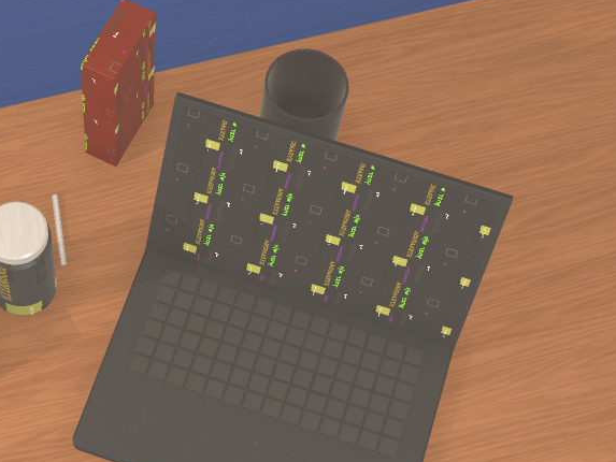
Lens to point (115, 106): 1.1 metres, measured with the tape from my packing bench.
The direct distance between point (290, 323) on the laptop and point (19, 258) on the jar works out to 0.2 metres.
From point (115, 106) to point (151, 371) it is 0.2 metres.
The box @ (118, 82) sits 1.1 metres from the camera.
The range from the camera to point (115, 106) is 1.1 metres.
